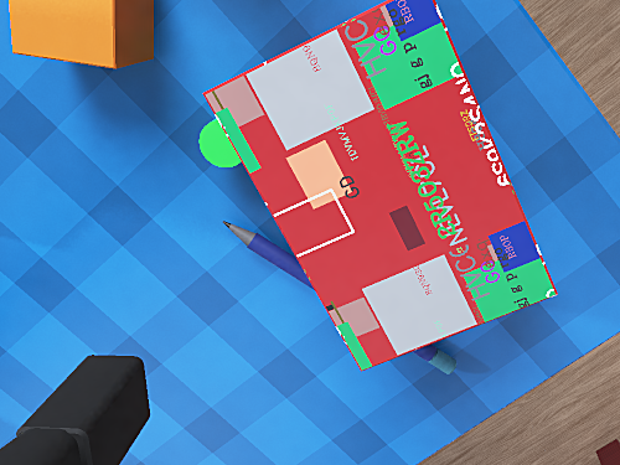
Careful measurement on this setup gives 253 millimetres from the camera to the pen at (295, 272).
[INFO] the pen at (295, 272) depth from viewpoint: 253 millimetres
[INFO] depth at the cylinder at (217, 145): 221 millimetres
